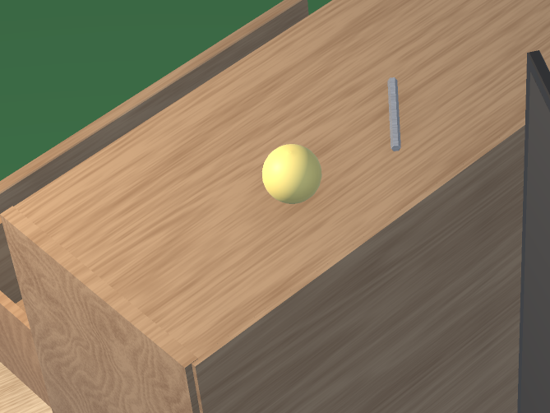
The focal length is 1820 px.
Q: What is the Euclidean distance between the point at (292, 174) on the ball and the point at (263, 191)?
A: 45 mm
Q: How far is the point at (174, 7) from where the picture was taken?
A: 3479 mm
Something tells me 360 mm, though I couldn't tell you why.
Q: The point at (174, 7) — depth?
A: 3479 mm
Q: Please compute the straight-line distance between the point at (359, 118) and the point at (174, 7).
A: 2237 mm
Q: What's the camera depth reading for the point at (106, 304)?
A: 1175 mm
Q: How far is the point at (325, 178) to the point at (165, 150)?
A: 116 mm
